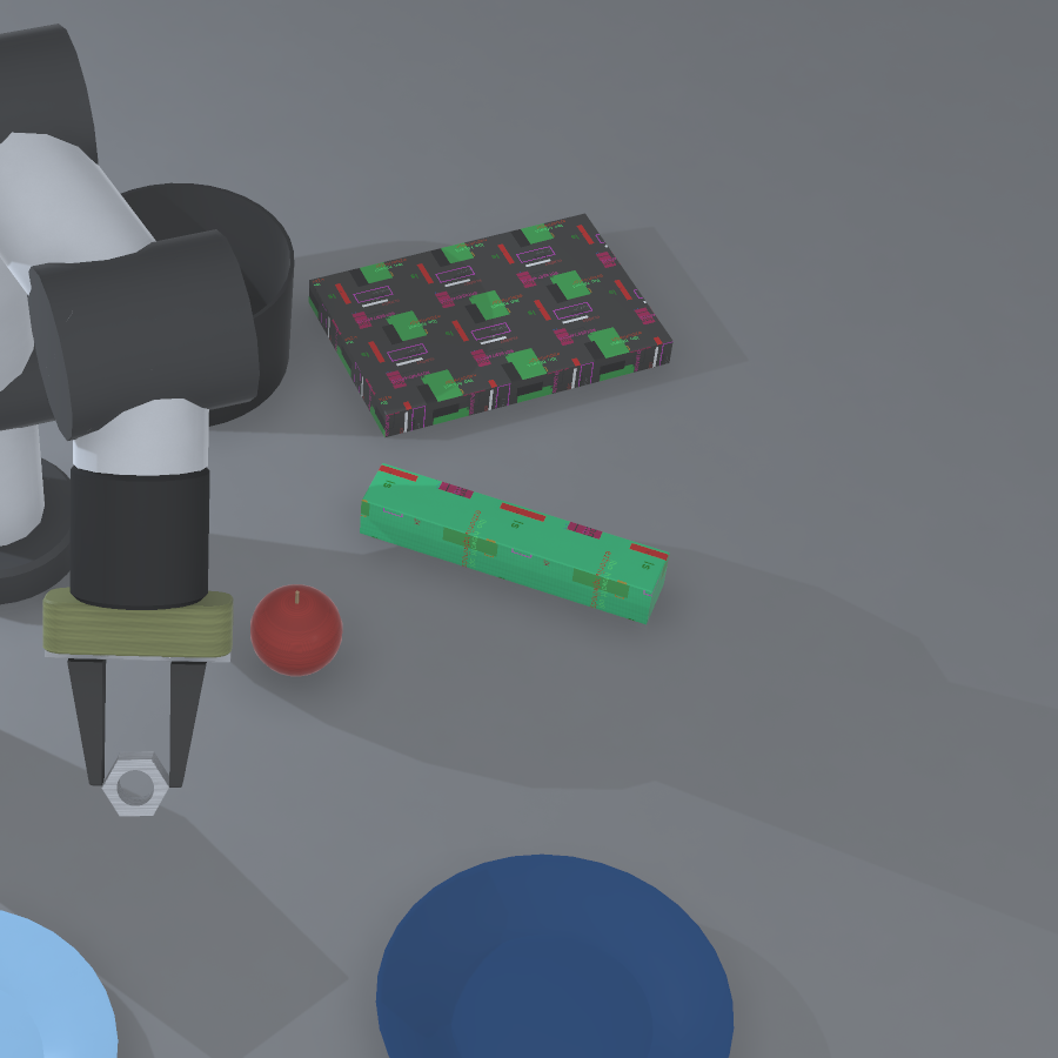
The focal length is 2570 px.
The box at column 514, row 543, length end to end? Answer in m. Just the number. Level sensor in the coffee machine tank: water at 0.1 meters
0.22
